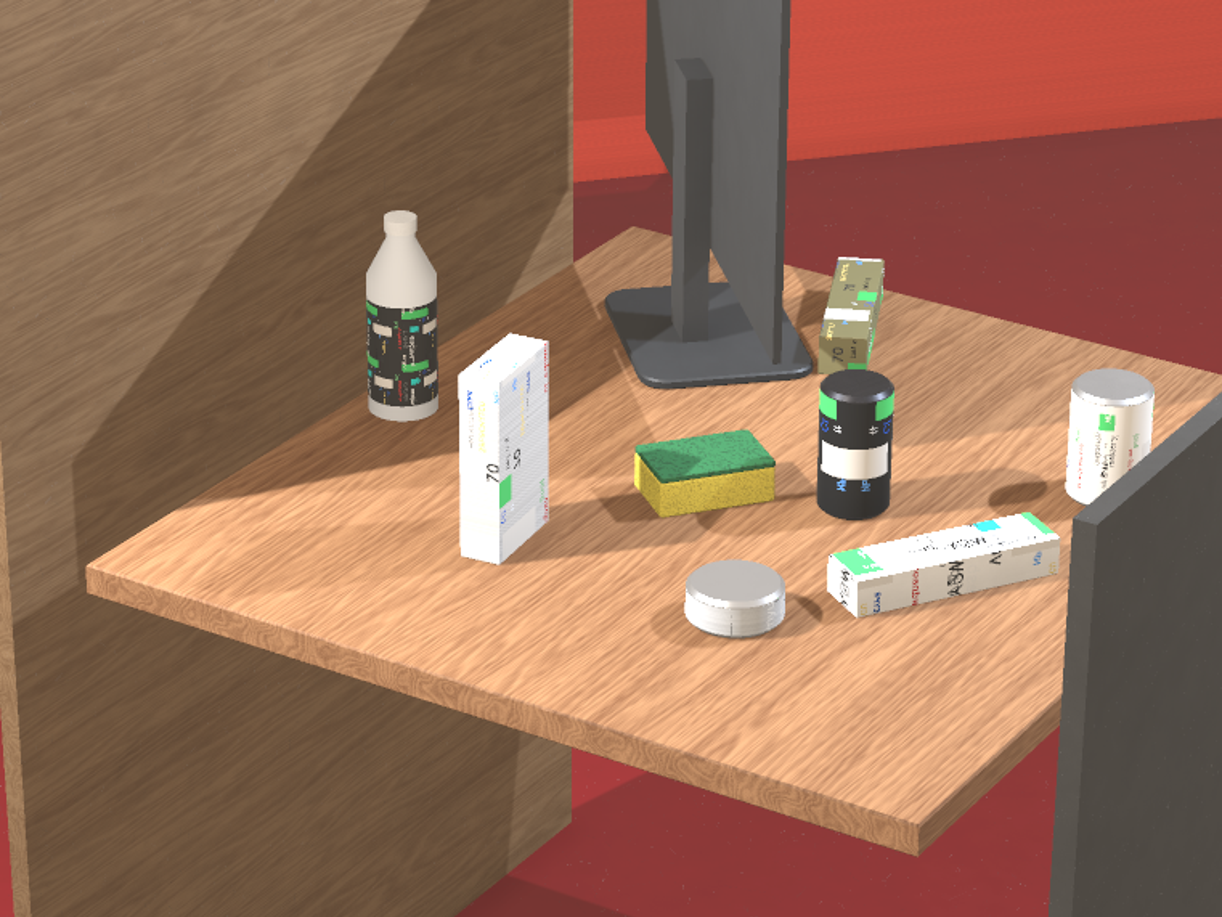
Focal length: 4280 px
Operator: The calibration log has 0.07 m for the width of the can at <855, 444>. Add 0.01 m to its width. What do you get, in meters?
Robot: 0.08 m
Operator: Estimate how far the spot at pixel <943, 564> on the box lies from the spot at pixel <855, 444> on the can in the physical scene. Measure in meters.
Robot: 0.18 m
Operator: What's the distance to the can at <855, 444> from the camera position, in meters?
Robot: 4.05 m
